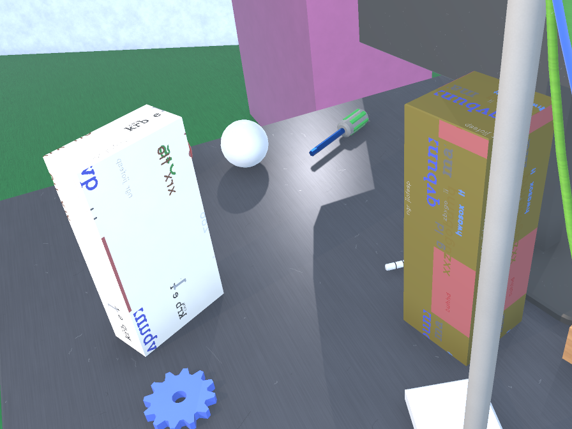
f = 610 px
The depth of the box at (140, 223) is 464 mm.
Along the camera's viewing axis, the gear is 462 mm out.
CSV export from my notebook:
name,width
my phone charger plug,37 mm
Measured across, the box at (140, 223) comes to 99 mm.
